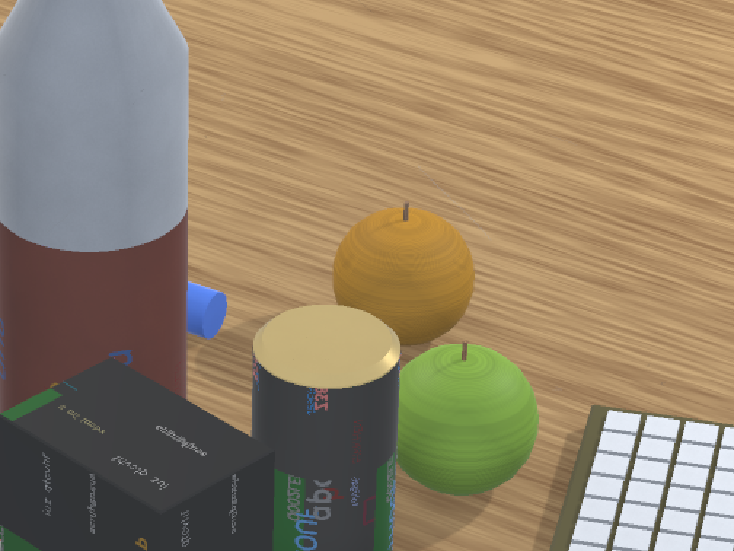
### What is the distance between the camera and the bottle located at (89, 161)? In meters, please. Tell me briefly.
Around 1.55 metres.

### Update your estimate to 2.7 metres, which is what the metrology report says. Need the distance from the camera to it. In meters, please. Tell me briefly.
According to the information above, 2.7 metres.

